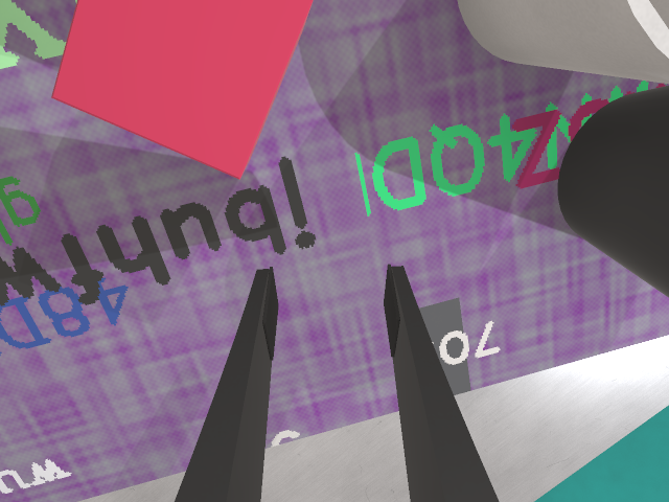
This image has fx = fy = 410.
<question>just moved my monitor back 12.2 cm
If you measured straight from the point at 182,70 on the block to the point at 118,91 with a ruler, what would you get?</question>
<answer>About 1.5 cm apart.</answer>
